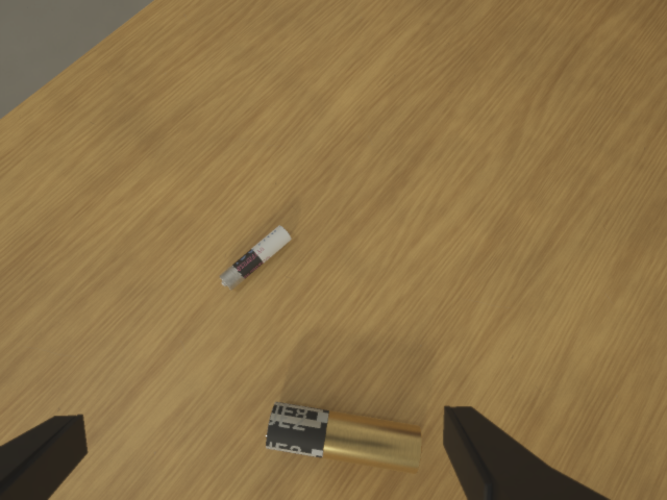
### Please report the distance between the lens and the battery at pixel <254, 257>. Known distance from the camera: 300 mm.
You said it's 300 mm.

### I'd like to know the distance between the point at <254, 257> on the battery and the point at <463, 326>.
I get 152 mm.

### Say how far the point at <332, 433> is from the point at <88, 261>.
Straight line: 212 mm.

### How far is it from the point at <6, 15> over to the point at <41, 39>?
170 mm

